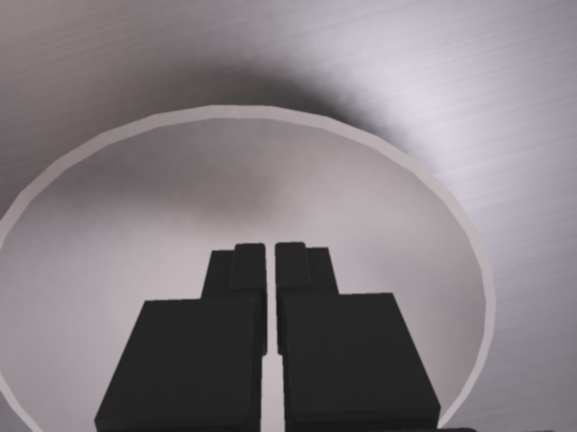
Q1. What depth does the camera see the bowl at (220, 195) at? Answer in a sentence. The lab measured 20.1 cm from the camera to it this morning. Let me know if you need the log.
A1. The scene depth at the bowl at (220, 195) is 20.1 cm.

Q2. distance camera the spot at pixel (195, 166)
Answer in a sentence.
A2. Seen from the camera, the spot at pixel (195, 166) lies at a depth of 18.3 cm.

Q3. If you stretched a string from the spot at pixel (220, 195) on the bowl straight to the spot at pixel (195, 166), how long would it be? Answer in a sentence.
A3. As the crow flies, the spot at pixel (220, 195) on the bowl to the spot at pixel (195, 166) is 2.3 cm.

